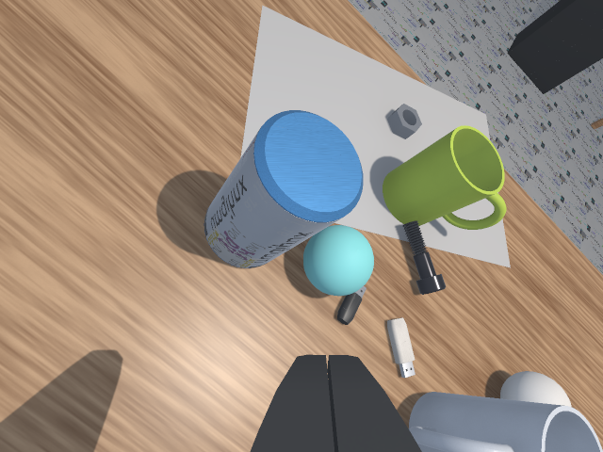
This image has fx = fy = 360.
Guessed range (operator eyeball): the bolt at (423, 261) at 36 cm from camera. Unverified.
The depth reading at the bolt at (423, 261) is 34.7 cm.
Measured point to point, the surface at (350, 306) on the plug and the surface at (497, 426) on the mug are 12.8 cm apart.
